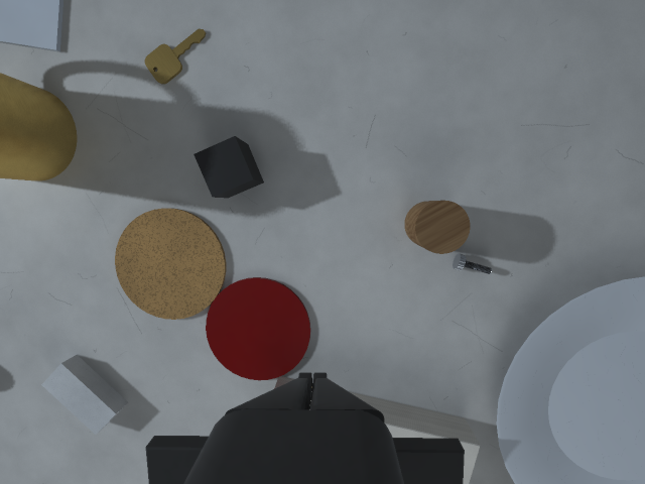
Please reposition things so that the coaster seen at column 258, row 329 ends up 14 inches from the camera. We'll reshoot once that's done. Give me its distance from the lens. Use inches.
11.9 inches.

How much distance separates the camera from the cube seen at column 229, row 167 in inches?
10.1 inches.

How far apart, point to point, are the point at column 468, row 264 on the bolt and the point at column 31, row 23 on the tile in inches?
17 inches.

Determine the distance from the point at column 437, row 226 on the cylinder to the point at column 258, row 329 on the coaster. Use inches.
7.2 inches.

